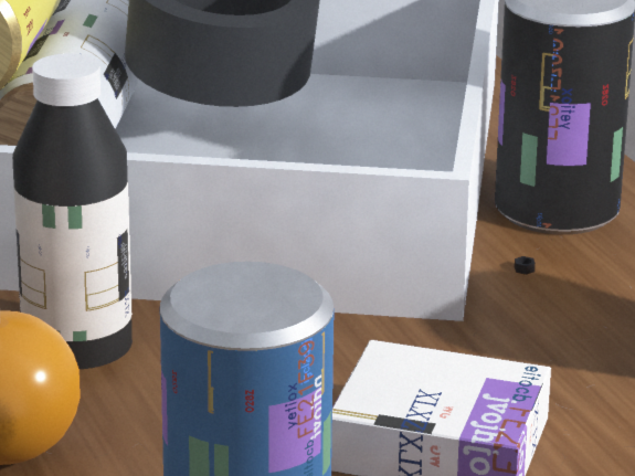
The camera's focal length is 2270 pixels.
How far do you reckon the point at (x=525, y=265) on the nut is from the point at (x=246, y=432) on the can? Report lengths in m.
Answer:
0.326m.
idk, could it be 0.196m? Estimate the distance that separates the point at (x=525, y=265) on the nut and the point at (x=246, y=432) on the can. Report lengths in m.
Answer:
0.326m.
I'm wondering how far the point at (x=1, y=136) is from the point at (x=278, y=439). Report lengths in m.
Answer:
0.396m.
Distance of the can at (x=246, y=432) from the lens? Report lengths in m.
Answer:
0.849m.
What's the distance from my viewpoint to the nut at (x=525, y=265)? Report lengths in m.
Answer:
1.142m.
